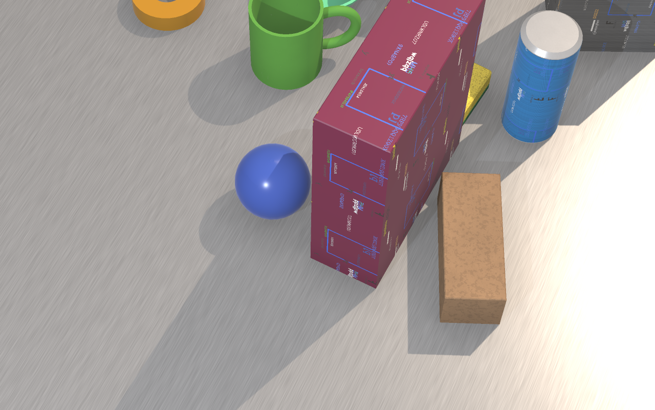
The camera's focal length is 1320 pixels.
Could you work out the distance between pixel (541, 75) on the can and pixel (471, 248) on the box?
My estimate is 0.161 meters.
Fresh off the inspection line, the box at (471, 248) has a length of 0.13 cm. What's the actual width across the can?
It measures about 0.052 meters.
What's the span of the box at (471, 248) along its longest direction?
It looks closer to 0.131 meters, so I'd double-check that 0.13 cm.
